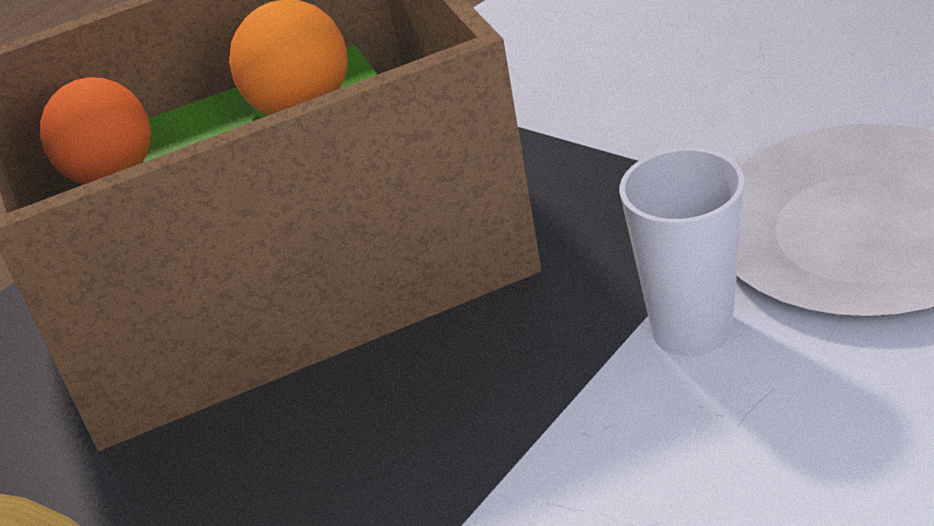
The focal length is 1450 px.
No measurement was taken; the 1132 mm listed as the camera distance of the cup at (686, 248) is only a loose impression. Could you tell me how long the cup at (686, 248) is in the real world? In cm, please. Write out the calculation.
Depth ≈ 83.2 cm
Edge pixels: (668, 351), (685, 147)
Apparent size = √((685 - 668)² + (351 - 147)²) = 205 px
Real size = depth × apparent size / focal length = 83.2 × 205 / 1450 = 11.8 cm
